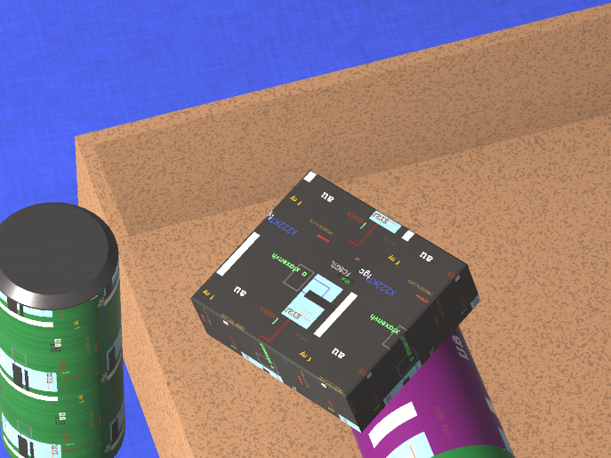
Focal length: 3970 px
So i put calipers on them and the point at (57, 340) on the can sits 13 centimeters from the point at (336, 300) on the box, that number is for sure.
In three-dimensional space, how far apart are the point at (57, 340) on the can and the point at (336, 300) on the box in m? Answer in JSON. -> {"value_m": 0.13}
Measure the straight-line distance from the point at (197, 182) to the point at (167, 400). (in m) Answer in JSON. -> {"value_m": 0.15}
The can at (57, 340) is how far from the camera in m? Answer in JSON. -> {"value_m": 1.73}
